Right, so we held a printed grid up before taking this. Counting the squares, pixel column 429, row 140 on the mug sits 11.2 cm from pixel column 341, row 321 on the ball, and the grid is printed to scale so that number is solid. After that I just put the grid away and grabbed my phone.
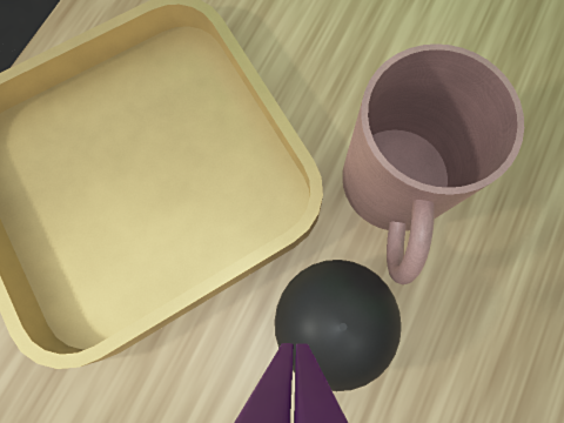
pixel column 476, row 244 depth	18.9 cm
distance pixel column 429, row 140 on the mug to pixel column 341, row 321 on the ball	11.2 cm
